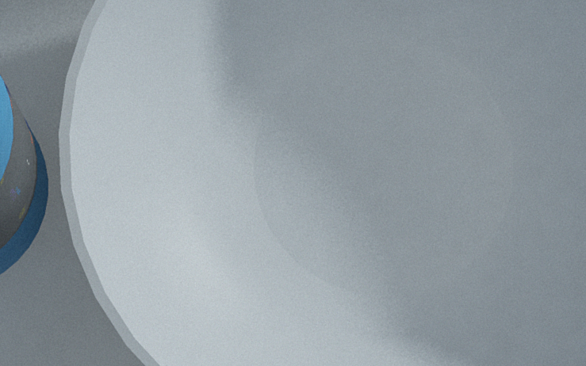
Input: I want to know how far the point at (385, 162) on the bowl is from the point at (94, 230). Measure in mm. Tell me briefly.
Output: About 92 millimetres apart.
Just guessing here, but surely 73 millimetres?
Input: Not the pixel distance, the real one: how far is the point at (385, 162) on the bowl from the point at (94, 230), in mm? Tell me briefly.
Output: Estimated: 92 millimetres.
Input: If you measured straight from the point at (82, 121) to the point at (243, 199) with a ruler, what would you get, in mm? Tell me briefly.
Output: Roughly 60 millimetres in a straight line.
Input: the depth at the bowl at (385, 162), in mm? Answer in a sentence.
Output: The camera is 1050 millimetres from the bowl at (385, 162).
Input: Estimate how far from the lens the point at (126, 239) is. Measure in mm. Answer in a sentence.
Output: The point at (126, 239) sits about 1024 millimetres away.
